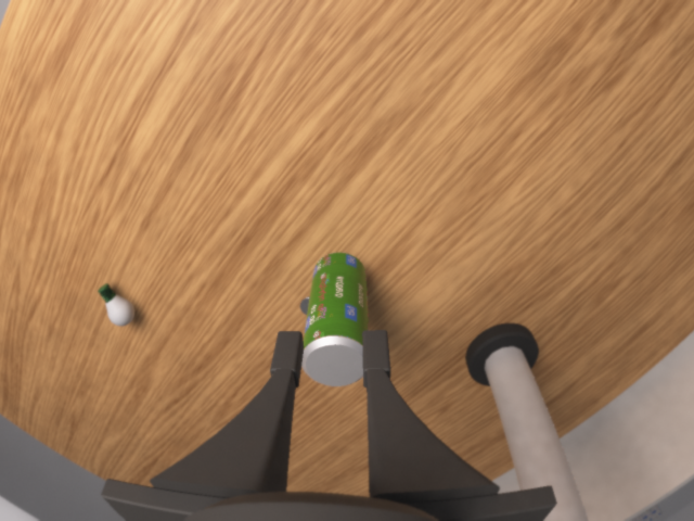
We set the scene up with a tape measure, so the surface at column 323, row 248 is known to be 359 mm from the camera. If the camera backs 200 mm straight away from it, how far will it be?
559 mm

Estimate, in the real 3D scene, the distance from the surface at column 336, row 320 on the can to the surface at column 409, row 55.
roughly 197 mm

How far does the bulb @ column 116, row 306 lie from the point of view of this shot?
roughly 369 mm

